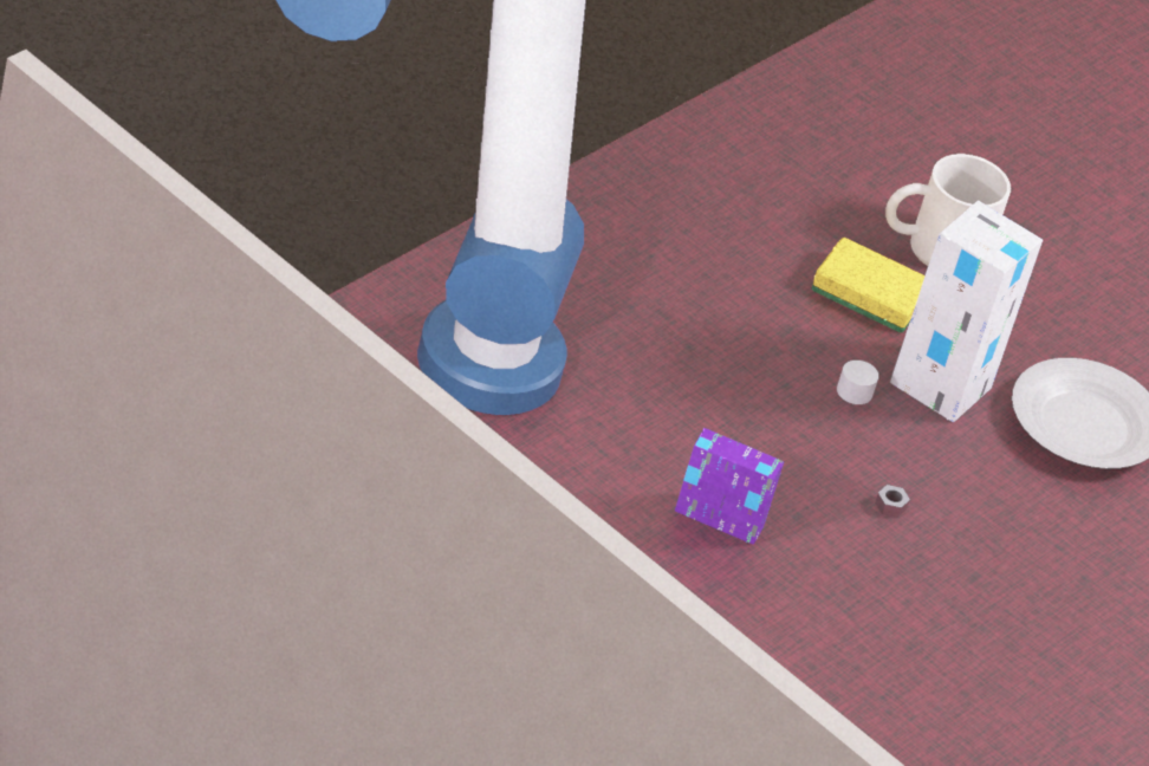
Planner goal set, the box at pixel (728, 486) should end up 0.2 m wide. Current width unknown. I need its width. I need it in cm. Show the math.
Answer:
Depth: about 455.9 cm
Opposite edges: (687, 468), (770, 503)
Size in pixels = sqrt((770 - 687)^2 + (503 - 468)^2) = 90 px
Focal length: about 5110 px
True size = depth * size in pixels / focal length = 455.9 * 90 / 5110 = 8.0 cm
